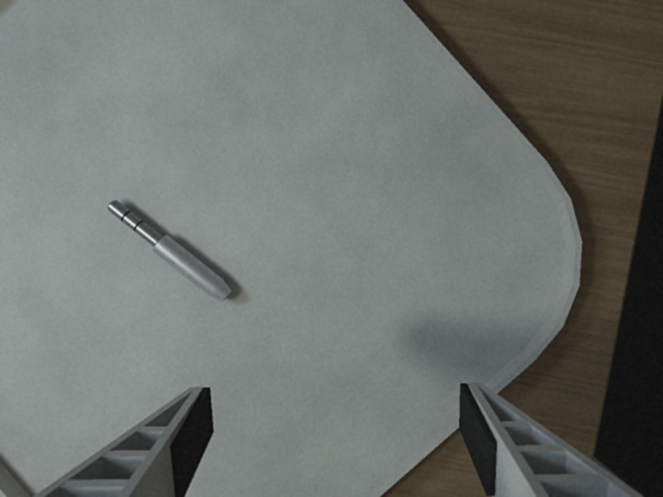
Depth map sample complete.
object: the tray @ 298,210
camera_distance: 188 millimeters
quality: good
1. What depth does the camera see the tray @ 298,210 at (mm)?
188 millimeters
